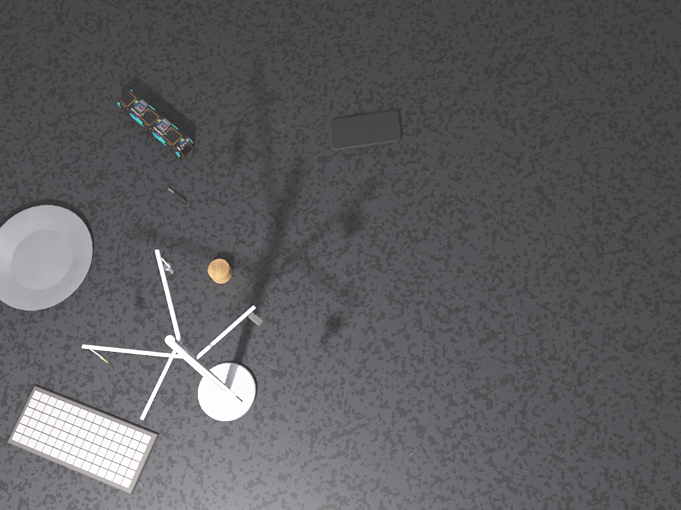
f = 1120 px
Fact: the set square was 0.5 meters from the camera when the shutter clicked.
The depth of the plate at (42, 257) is 2.49 meters.
